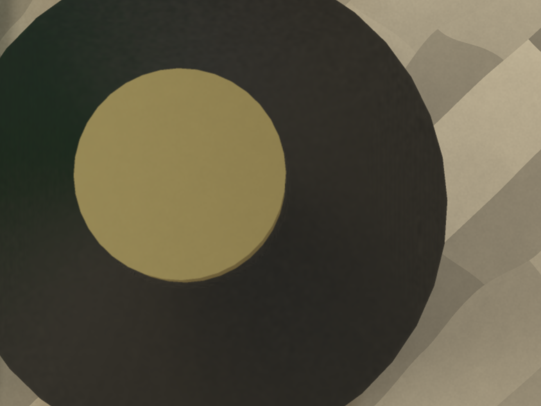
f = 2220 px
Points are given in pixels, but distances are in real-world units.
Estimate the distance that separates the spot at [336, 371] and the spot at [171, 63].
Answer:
about 65 mm
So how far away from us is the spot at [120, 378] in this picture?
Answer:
about 369 mm
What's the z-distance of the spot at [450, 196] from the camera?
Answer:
about 625 mm
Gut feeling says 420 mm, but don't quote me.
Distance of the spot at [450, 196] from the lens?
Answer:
about 625 mm
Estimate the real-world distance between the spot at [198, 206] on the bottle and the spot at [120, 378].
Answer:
about 64 mm
